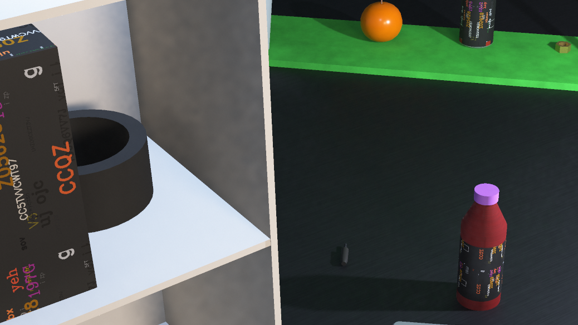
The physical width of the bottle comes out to 0.06 meters.
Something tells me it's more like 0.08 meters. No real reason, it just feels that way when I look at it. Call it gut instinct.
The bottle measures 0.06 meters across.
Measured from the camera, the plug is 1.4 meters away.
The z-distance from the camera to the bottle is 1.26 meters.
